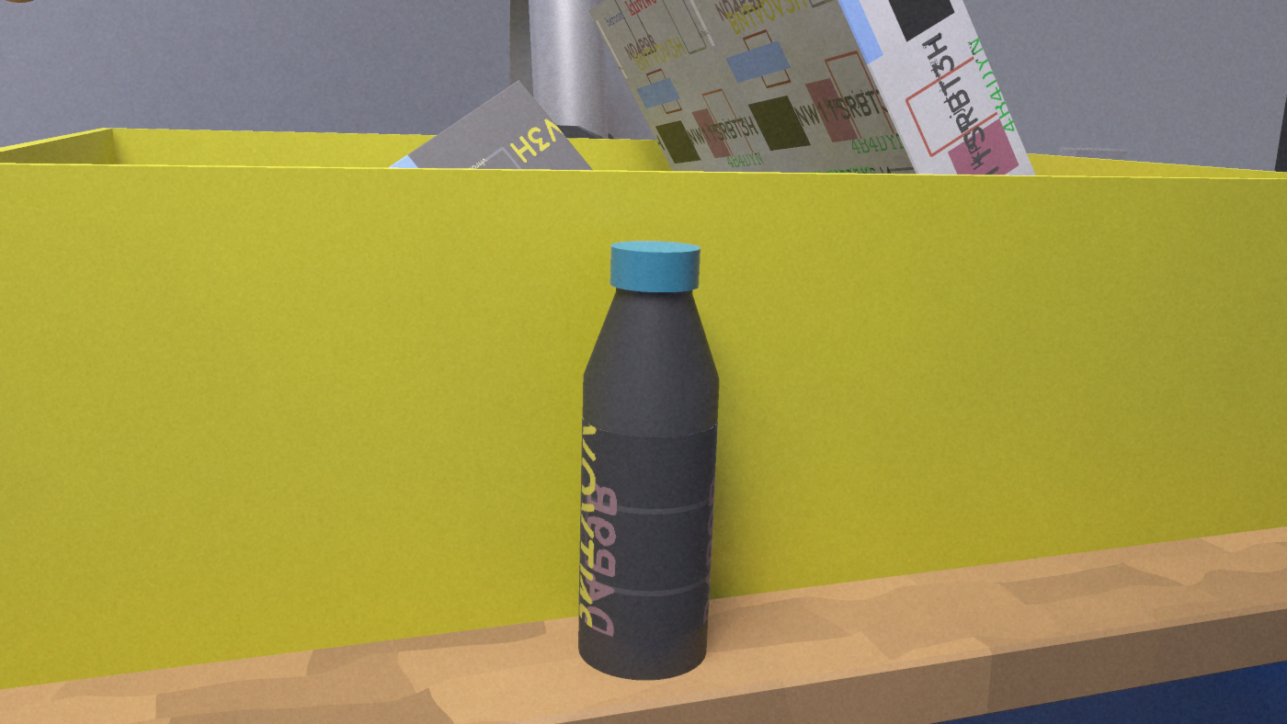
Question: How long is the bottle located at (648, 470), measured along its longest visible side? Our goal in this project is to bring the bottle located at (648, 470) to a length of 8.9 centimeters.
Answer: approx. 15 centimeters

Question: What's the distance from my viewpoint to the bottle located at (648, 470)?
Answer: approx. 35.5 centimeters

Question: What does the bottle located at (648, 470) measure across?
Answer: approx. 4.6 centimeters

